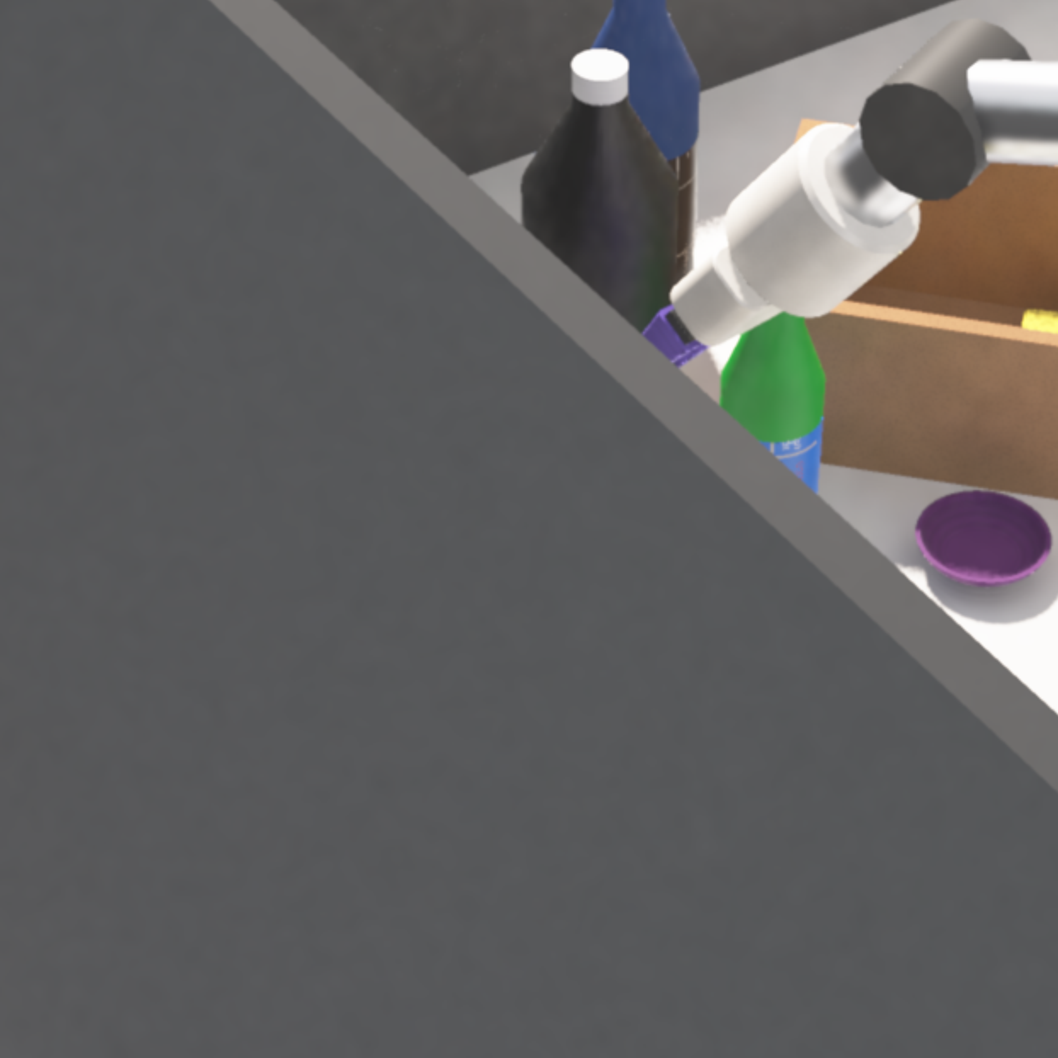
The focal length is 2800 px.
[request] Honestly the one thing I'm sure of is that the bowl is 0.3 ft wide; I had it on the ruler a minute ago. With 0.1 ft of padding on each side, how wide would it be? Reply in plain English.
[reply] Going by the figure you gave, it's 0.5 ft.
